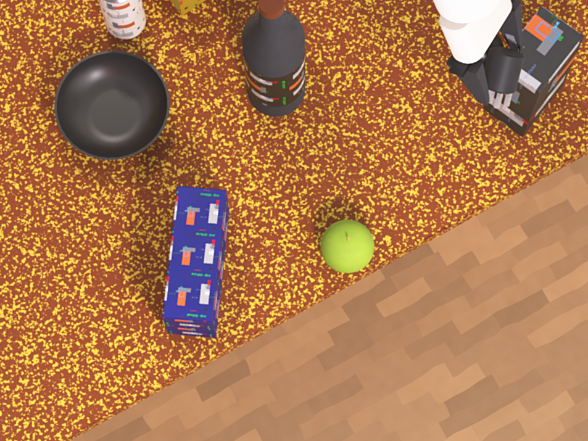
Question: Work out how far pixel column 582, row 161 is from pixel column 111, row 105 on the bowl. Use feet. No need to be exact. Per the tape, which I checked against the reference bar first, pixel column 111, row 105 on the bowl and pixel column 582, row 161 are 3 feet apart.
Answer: 3 feet

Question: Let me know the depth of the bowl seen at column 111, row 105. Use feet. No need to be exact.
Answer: approximately 7 feet

